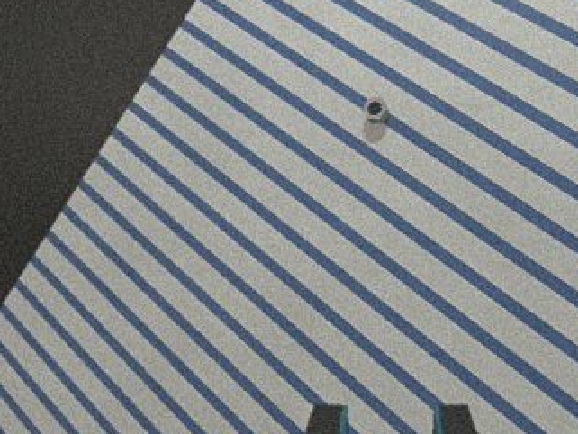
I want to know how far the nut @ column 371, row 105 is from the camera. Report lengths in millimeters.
352 mm
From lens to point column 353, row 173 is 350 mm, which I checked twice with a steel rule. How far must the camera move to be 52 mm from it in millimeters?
298 mm
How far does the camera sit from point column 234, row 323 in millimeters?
374 mm
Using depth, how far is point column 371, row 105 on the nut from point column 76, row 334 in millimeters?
316 mm
